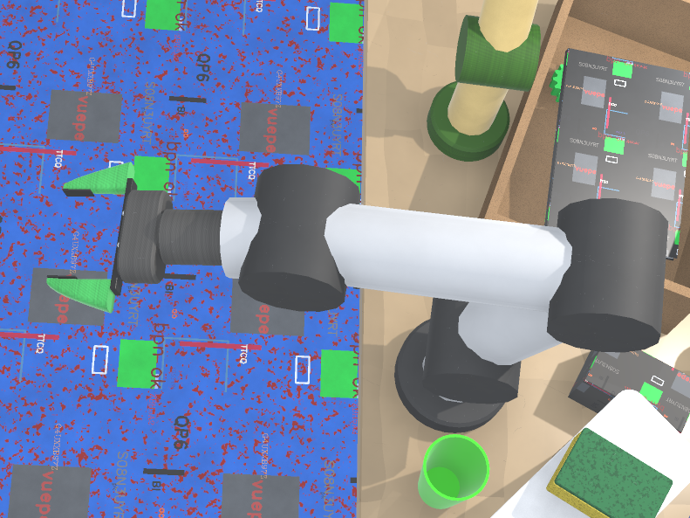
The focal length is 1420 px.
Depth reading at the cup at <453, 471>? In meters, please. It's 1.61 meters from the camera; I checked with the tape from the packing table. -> 1.61 meters.
